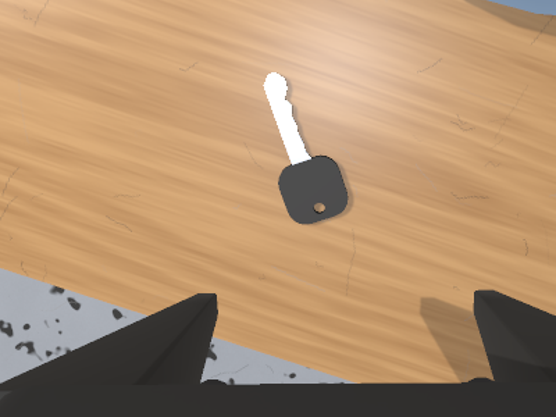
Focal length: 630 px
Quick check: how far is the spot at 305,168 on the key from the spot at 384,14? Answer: About 5.8 cm
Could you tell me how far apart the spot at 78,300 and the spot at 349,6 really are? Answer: About 14.6 cm
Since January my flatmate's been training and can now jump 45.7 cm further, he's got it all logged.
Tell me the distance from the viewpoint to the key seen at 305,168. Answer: About 21.7 cm
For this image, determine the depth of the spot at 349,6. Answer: About 20.4 cm
